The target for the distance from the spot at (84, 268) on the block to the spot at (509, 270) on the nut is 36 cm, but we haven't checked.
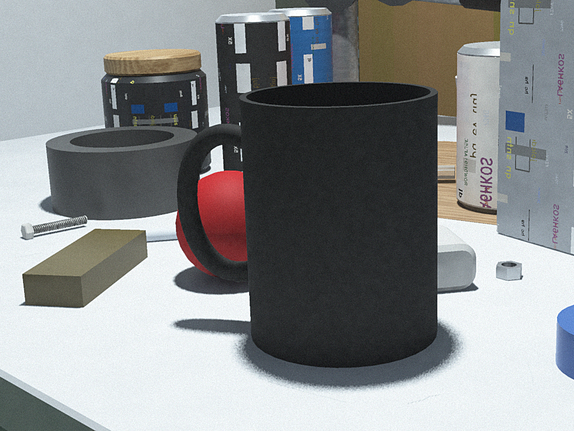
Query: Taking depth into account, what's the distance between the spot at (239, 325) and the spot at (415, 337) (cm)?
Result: 9 cm
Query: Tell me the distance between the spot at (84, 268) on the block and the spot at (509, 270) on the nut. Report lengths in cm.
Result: 22.4 cm
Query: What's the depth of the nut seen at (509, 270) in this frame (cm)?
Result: 49.9 cm
